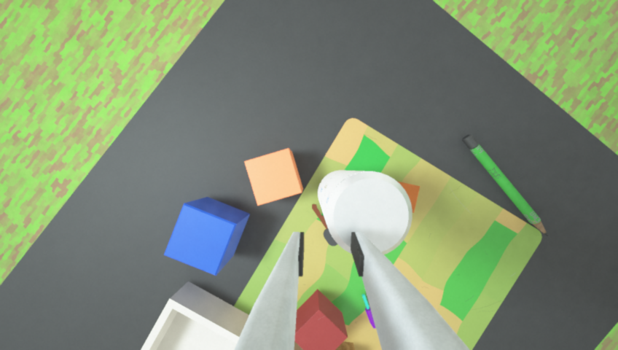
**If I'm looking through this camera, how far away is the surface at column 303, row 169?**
272 millimetres

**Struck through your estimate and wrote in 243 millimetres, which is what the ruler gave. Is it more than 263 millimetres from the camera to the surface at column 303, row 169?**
no

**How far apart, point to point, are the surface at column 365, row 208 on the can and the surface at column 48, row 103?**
1582 millimetres

